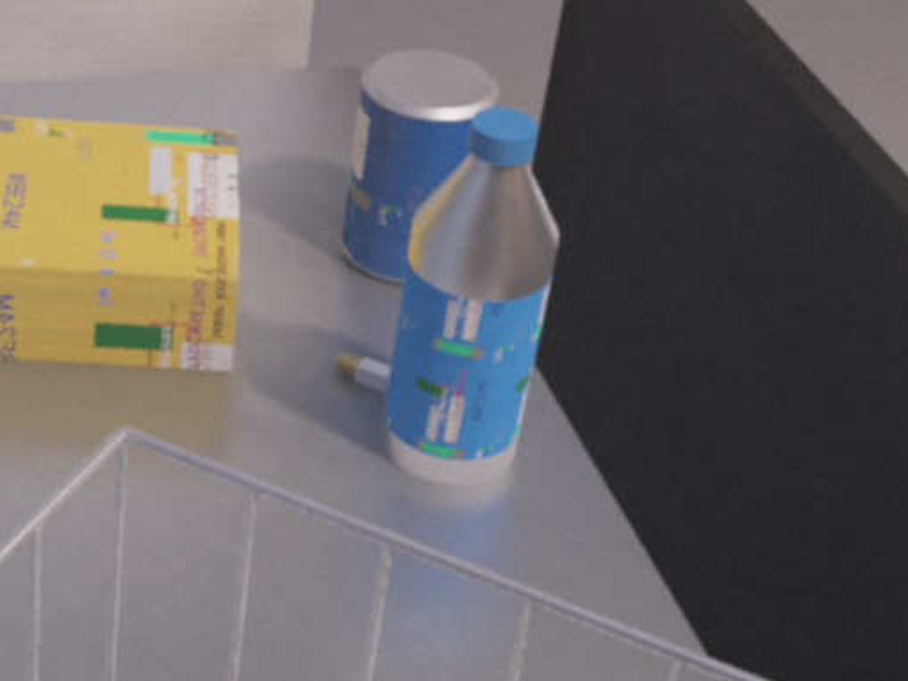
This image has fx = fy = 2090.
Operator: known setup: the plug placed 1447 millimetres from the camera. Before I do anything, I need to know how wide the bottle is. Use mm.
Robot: 89 millimetres wide.
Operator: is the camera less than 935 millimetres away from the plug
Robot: No
